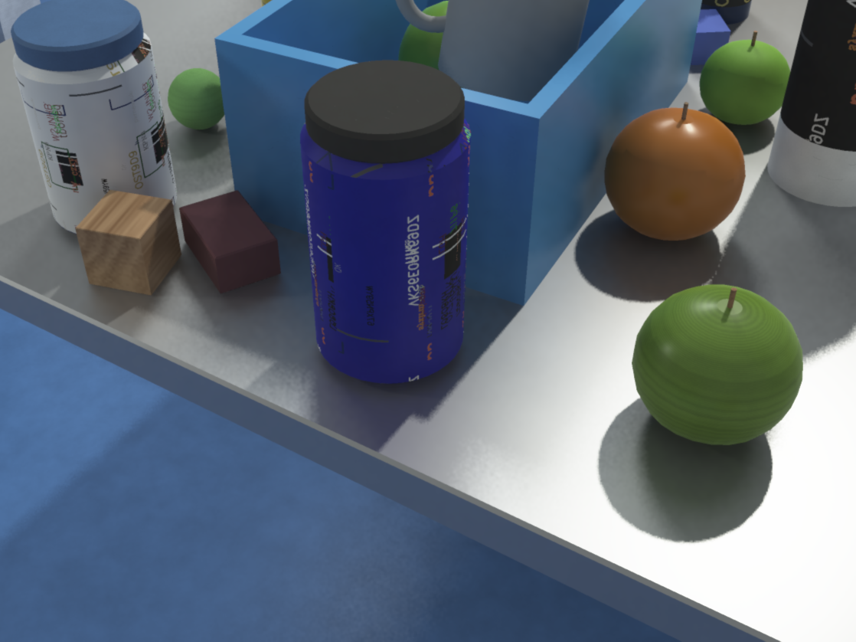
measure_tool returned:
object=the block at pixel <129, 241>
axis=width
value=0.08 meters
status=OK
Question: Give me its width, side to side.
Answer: 0.08 meters wide.

